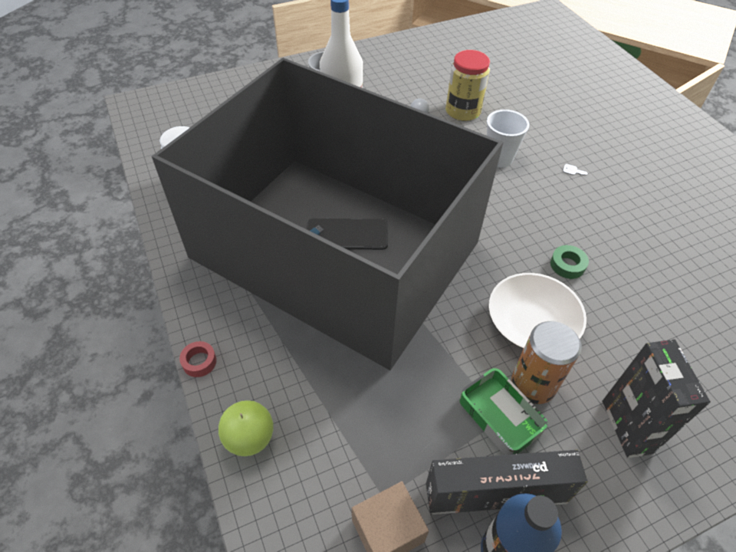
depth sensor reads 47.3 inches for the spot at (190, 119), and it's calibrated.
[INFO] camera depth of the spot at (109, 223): 81.5 inches
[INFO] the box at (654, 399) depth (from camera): 27.1 inches
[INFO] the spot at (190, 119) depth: 47.3 inches
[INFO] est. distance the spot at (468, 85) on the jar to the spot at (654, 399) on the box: 27.9 inches
